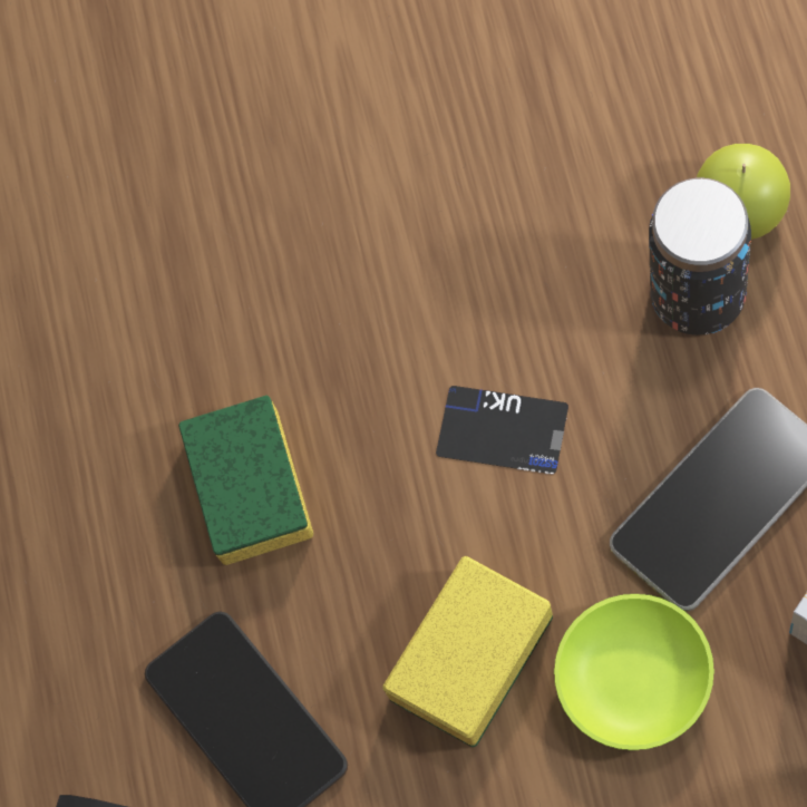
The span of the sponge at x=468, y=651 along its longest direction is 0.11 m.
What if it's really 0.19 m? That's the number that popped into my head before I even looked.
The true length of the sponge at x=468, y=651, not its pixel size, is 0.11 m.
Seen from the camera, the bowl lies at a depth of 1.37 m.
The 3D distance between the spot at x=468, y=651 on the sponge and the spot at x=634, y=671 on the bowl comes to 0.11 m.
